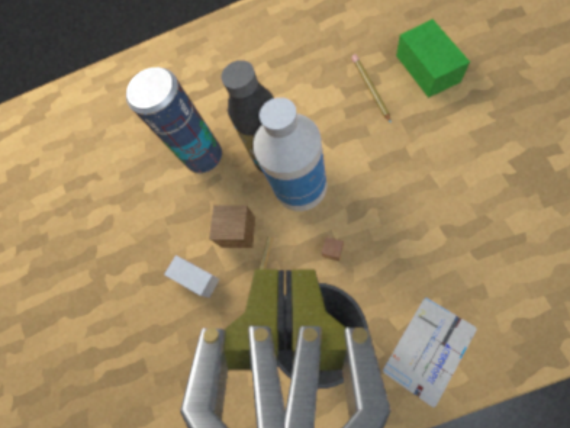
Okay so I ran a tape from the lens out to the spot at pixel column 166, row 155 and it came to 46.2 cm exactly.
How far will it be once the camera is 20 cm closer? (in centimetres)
26.2 cm.
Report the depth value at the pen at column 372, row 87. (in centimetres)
43.3 cm.
